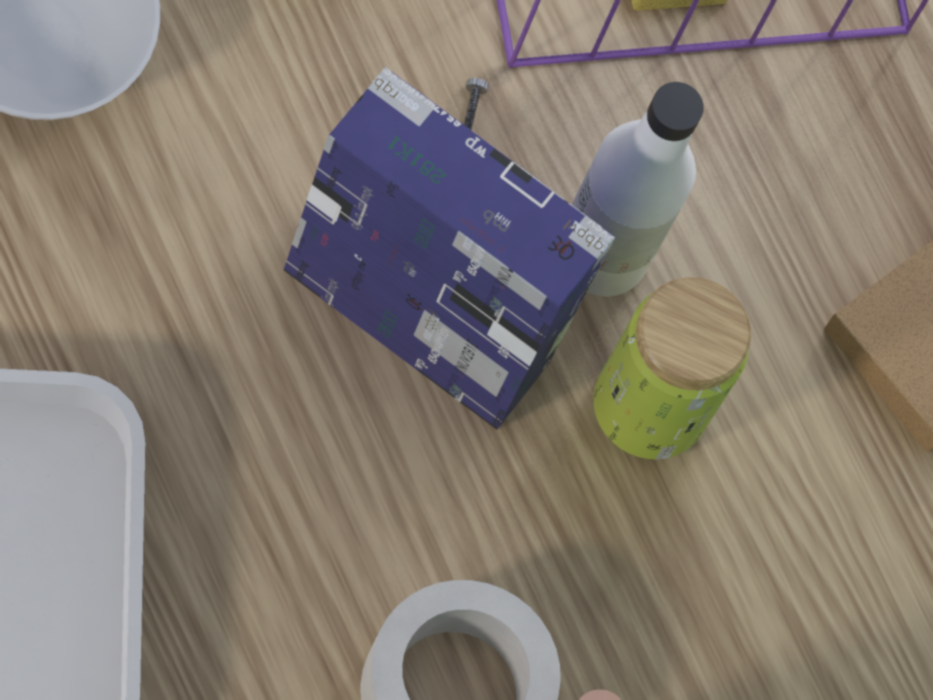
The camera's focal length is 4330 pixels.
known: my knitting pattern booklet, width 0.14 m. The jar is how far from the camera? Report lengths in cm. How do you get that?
True size ≈ 7.2 cm
Edges: (620, 338), (725, 398)
Size in pixels = √((725 - 620)² + (398 - 338)²) = 121 px
Depth = focal length × true size / size in pixels = 4330 × 7.2 / 121 = 257.7 cm
